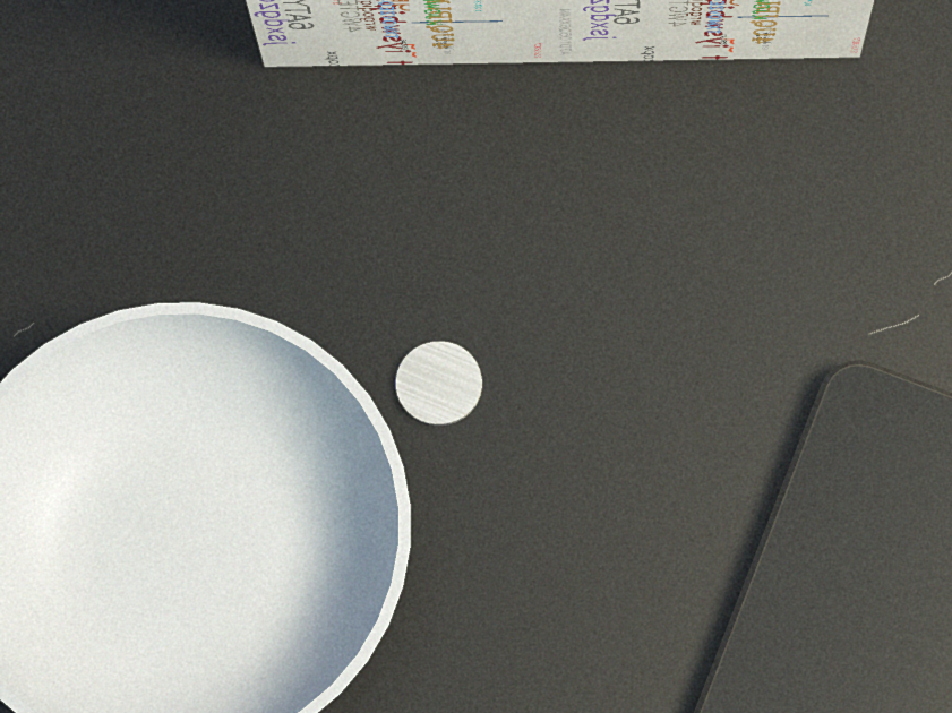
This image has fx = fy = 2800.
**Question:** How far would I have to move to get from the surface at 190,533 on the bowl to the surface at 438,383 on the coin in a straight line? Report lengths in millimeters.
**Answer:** 75

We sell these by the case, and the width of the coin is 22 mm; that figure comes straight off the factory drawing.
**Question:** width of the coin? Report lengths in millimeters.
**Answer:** 22

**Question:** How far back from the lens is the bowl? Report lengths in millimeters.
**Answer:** 704

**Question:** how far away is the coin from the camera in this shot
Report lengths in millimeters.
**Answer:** 716

